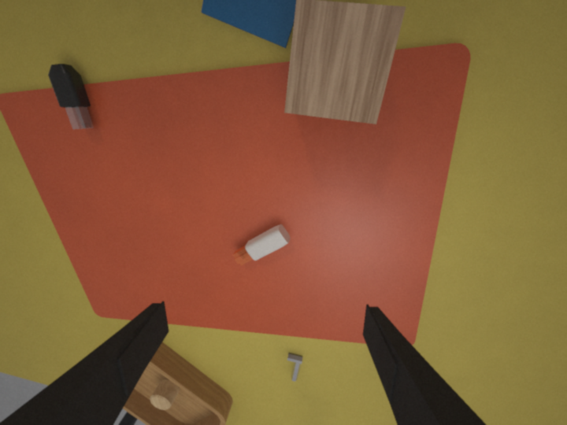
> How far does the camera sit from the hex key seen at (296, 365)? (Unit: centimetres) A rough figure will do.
about 24 cm
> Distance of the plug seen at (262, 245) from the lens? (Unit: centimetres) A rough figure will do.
about 18 cm
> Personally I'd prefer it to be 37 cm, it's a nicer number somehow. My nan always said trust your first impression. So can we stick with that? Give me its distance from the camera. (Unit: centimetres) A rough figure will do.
about 18 cm
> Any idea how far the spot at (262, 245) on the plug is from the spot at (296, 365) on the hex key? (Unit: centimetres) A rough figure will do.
about 15 cm
